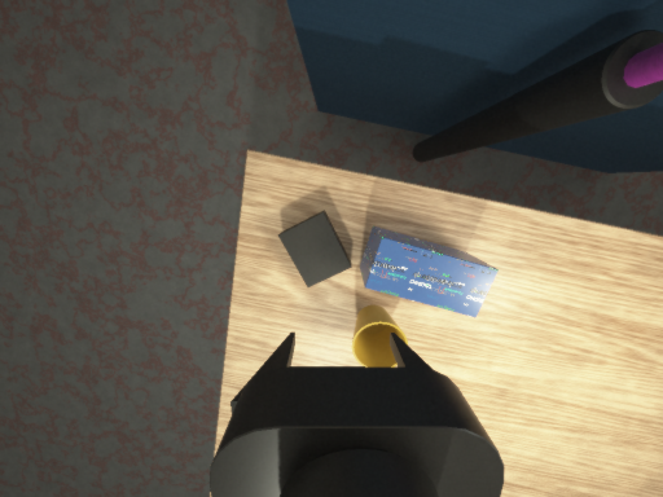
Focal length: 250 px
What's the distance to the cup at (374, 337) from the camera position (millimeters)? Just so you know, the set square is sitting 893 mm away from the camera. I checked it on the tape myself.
442 mm
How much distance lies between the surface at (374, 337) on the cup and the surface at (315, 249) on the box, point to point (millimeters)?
193 mm
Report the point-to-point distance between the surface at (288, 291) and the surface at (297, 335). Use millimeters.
87 mm
